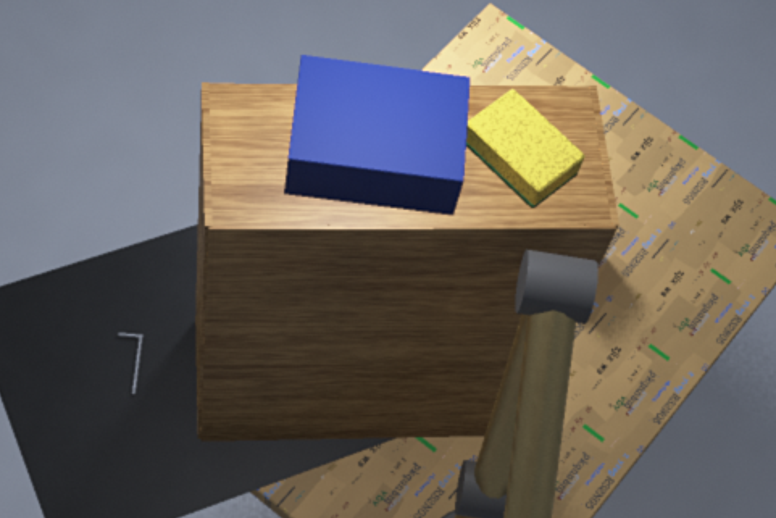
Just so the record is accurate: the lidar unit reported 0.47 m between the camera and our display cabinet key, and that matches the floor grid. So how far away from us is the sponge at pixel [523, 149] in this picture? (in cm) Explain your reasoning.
Physical span: about 11.0 cm
Opposite edges: (482, 109), (562, 186)
Apparent span = sqrt((562 - 482)^2 + (186 - 109)^2) = 111 px
Focal length: about 1560 px
Depth = focal length * physical span / apparent span = 1560 * 11.0 / 111 = 154.6 cm
